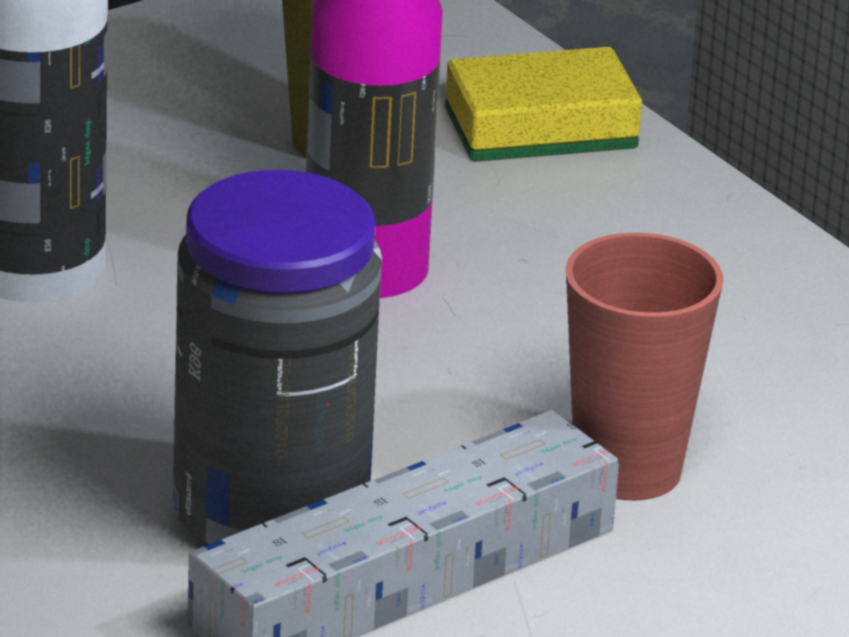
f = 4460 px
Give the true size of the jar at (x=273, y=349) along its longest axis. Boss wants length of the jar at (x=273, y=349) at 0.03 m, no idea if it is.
around 0.15 m

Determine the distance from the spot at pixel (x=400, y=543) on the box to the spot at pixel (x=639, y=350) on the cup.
around 0.14 m

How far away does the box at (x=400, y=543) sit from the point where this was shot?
around 1.86 m

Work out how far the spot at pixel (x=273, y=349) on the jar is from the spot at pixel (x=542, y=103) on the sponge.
around 0.39 m

